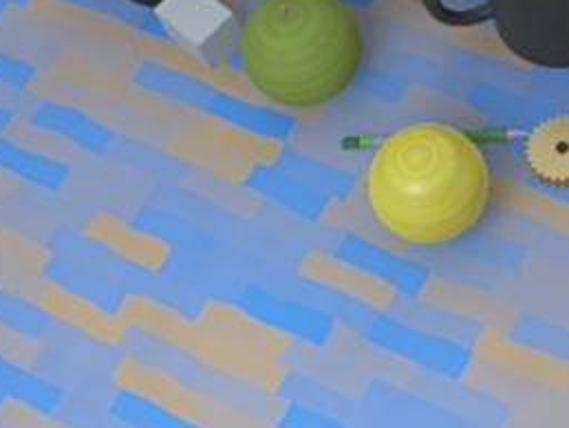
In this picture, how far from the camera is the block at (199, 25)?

1.028 m.

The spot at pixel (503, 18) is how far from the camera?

0.962 m.

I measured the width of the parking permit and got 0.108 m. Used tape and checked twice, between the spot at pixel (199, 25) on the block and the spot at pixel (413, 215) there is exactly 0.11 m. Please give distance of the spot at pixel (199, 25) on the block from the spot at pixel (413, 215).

0.11 m.

